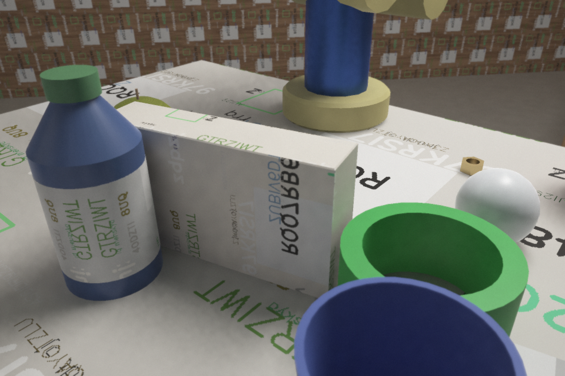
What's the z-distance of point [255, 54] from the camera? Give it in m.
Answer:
2.902
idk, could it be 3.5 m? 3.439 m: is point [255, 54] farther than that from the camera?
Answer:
No
